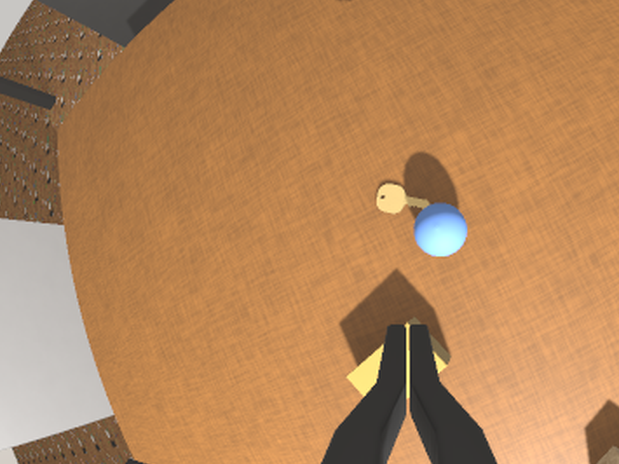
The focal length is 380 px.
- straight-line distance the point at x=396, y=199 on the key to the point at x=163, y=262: 11.2 inches
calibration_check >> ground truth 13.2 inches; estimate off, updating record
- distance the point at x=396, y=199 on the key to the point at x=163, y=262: 13.2 inches
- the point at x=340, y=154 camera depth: 15.6 inches
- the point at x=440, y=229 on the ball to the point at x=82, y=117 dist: 28.6 inches
